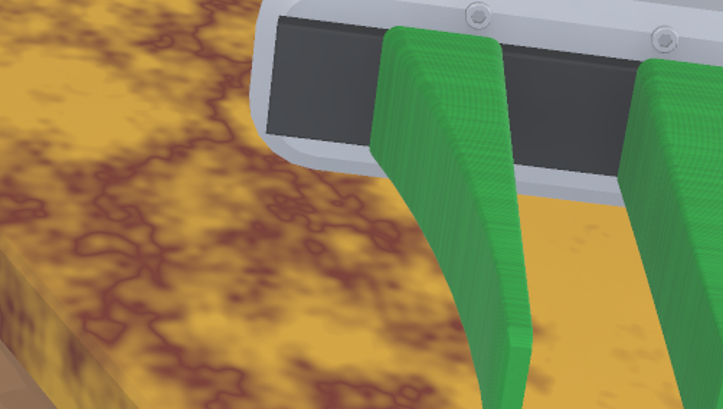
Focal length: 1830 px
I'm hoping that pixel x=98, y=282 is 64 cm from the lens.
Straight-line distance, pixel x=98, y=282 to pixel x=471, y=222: 23.2 cm.
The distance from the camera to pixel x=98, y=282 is 48 cm.
